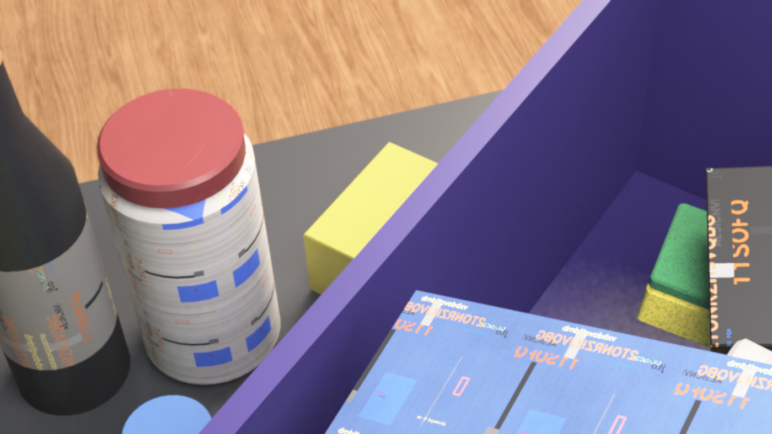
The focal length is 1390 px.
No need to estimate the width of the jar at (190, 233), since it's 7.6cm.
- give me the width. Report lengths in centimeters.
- 7.6 centimetres
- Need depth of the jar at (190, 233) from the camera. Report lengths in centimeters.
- 67.9 centimetres
